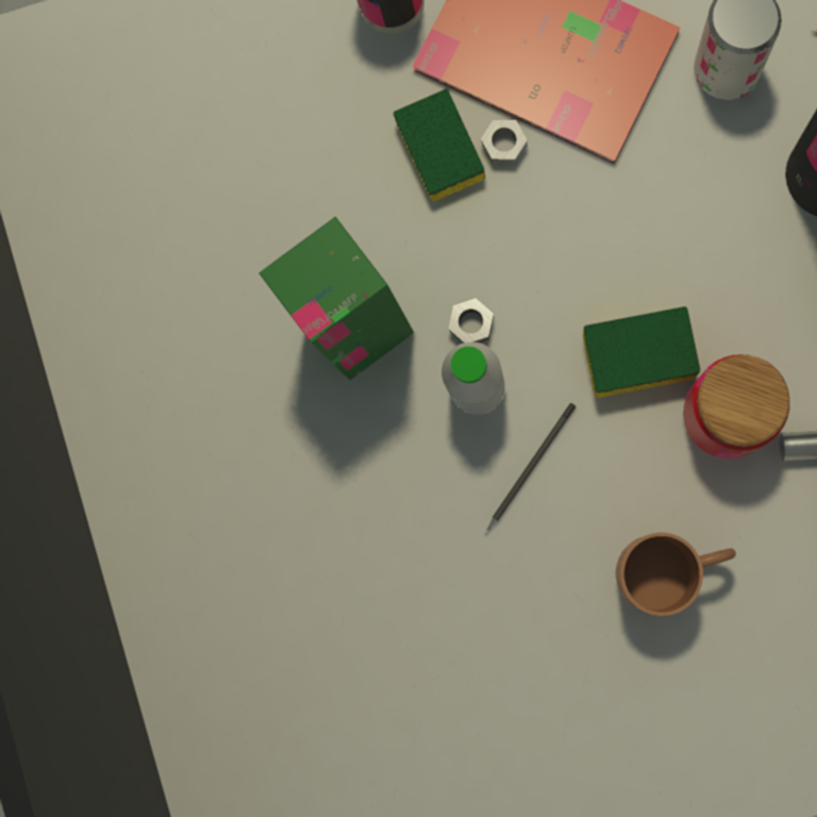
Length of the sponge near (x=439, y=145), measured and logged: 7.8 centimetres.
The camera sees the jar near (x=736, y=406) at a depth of 93.3 centimetres.
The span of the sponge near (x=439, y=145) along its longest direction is 7.8 centimetres.
